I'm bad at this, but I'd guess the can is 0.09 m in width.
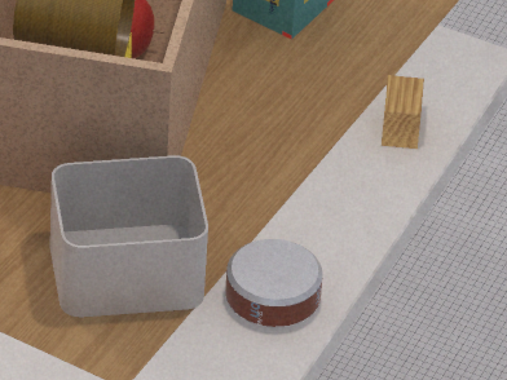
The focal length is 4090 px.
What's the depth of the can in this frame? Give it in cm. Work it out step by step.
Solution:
Real size ≈ 8.3 cm
Edges: (226, 283), (321, 283)
Apparent size = 321 - 226 = 95 px
Distance = focal length · real size / apparent size = 4090 · 8.3 / 95 = 357.3 cm
